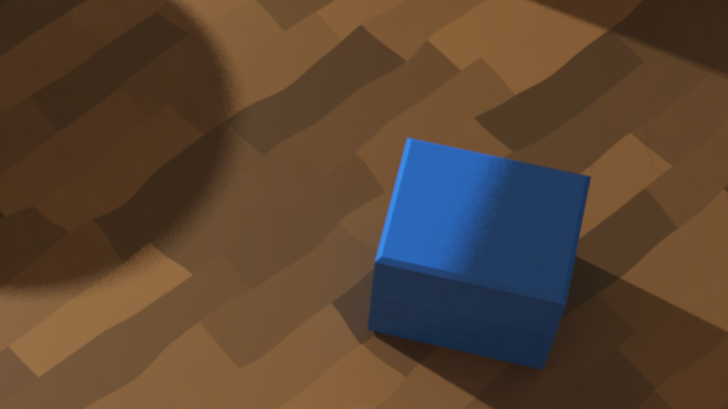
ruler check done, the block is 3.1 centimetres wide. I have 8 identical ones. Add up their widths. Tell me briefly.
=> That comes to 24.8 centimetres.
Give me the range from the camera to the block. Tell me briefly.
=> That's 26 centimetres.
